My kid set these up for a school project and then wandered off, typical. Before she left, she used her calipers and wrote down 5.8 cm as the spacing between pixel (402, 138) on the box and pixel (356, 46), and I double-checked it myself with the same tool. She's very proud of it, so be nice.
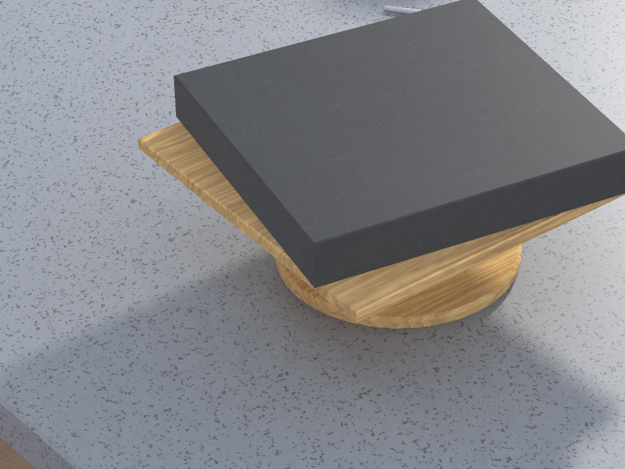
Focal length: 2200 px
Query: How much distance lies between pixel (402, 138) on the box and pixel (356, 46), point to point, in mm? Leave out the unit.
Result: 58
